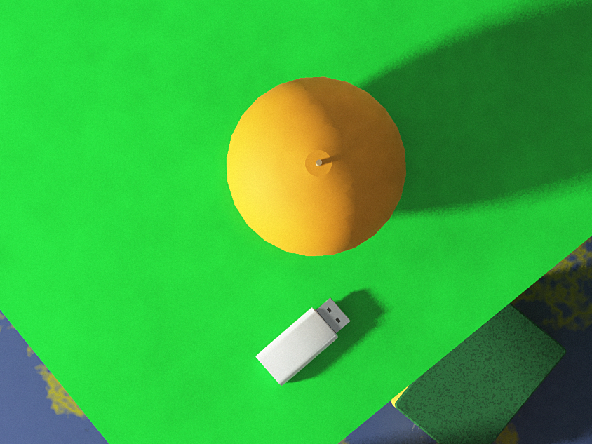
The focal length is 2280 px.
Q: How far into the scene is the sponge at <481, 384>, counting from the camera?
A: about 1312 millimeters
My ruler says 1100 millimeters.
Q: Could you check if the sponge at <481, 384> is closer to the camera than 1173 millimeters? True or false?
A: true
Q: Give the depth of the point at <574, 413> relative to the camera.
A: about 1132 millimeters
